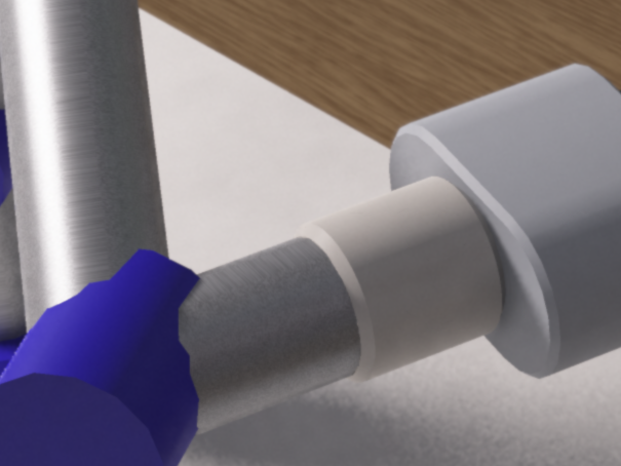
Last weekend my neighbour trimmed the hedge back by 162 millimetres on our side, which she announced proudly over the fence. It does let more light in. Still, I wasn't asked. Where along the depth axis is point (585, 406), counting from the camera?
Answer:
About 1447 millimetres
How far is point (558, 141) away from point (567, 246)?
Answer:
About 43 millimetres
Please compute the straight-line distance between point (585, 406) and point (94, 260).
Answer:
About 294 millimetres
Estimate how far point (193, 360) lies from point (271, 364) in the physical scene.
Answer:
About 24 millimetres
